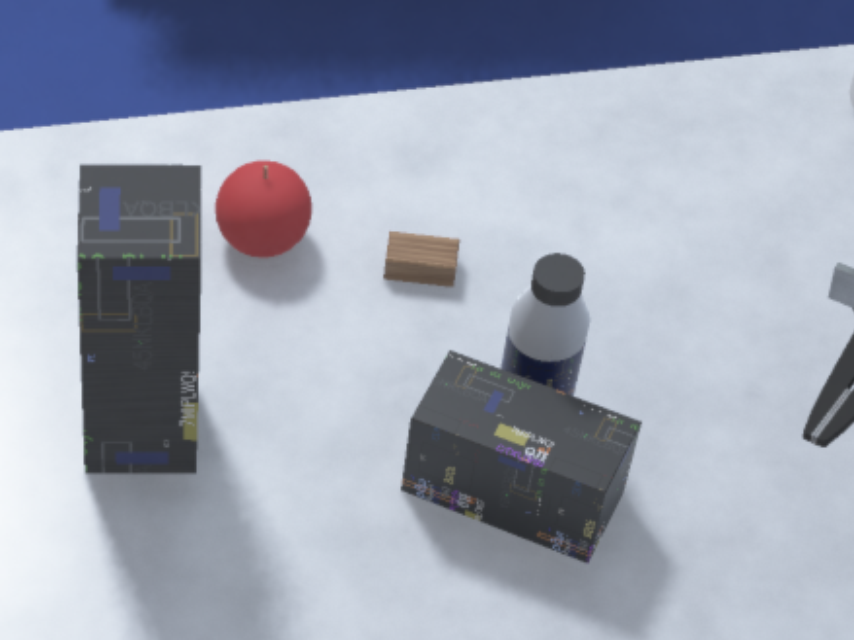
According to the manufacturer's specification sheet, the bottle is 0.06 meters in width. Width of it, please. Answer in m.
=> 0.06 meters
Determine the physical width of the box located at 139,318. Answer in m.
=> ~0.09 meters
